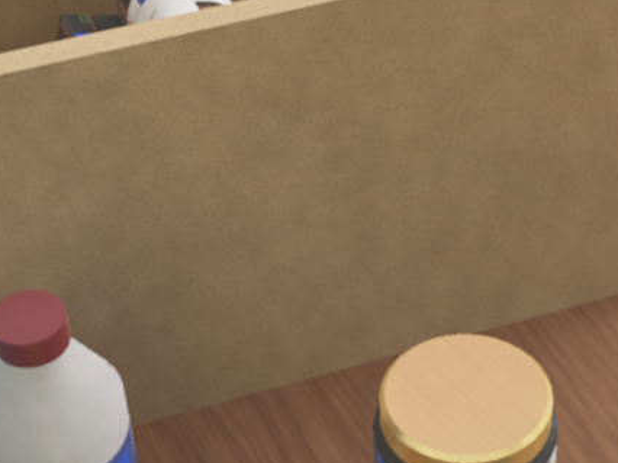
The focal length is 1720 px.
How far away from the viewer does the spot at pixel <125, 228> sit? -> 75.6cm
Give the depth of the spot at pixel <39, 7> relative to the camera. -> 96.4cm
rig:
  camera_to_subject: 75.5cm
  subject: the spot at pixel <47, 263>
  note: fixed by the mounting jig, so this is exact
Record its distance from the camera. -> 75.5cm
